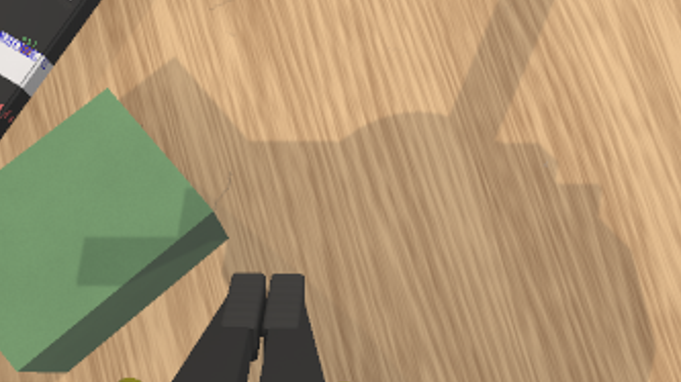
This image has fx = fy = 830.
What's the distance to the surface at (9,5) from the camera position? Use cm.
About 27.2cm.
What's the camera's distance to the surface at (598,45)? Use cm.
28.8cm.
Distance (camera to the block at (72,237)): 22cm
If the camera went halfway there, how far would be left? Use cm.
That would be 11cm.
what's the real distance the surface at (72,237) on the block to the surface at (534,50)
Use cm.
Straight line: 16.5cm.
